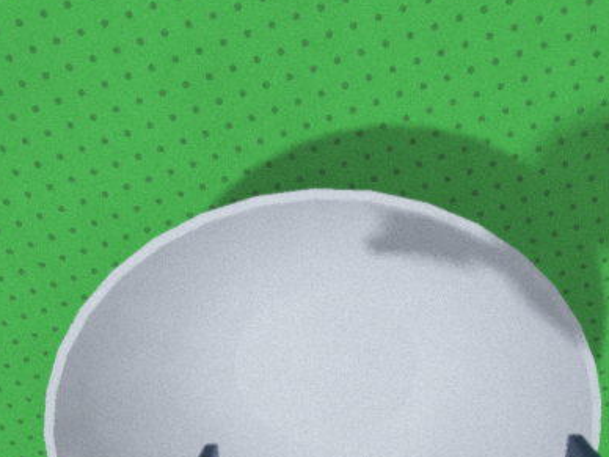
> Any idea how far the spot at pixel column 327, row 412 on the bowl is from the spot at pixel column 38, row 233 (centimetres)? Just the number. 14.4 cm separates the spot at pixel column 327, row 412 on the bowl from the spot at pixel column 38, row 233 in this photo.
14.4
